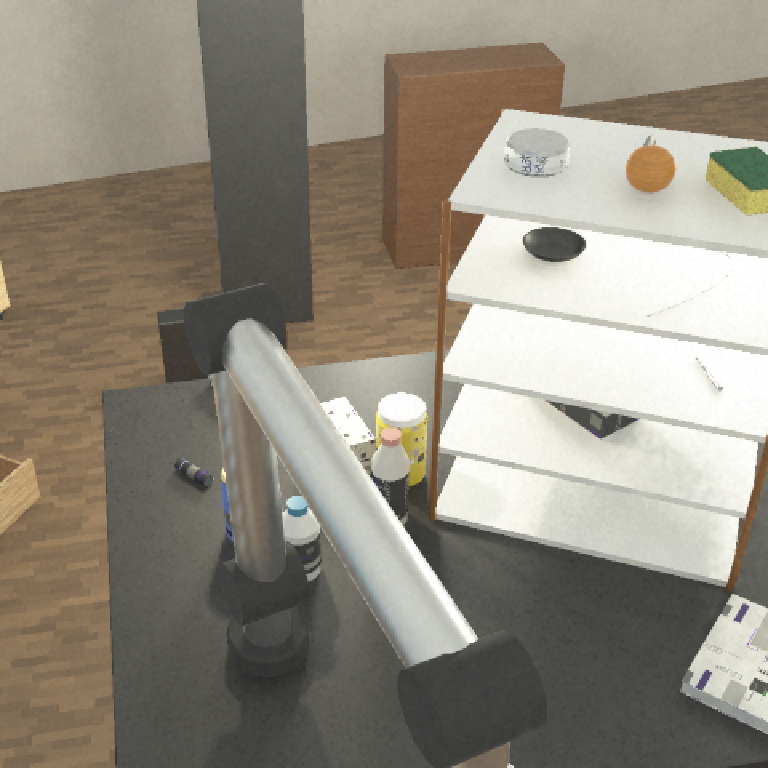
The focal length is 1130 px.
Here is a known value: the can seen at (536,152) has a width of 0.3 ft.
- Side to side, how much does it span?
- 0.3 ft.
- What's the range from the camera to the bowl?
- 5.9 ft.
